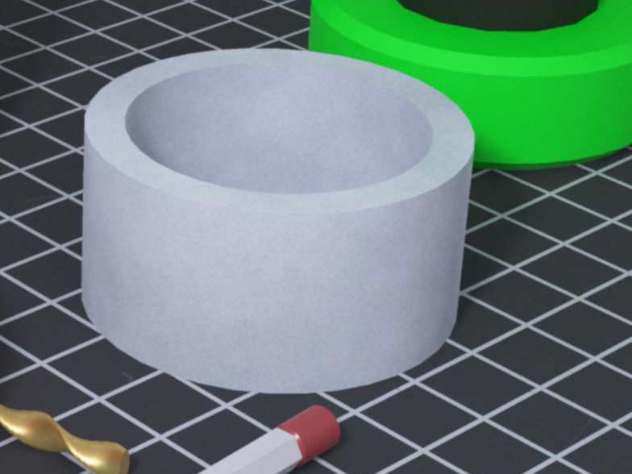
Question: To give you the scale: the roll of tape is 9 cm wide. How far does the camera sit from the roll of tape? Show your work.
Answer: Real size ≈ 9.0 cm (given)
Edge pixels: (83, 217), (465, 224)
Apparent size = √((465 - 83)² + (224 - 217)²) = 382 px
Focal length ≈ 2210 px
Distance from the camera = focal length · real size / apparent size = 2210 · 9.0 / 382 = 52.1 cm
